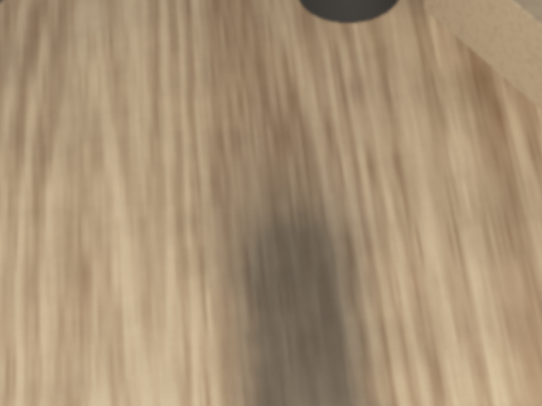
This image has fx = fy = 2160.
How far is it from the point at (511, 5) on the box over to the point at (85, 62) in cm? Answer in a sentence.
The distance from the point at (511, 5) on the box to the point at (85, 62) is 24 cm.
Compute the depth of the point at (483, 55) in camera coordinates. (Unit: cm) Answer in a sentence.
In camera coordinates, the point at (483, 55) has a depth of 117.5 cm.
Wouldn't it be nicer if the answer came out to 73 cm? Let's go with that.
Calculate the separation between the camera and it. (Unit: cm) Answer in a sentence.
Seen from the camera, the point at (483, 55) lies at a depth of 117.5 cm.
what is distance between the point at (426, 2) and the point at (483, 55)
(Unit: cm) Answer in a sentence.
Taking depth into account, the point at (426, 2) and the point at (483, 55) are 5.2 cm apart.
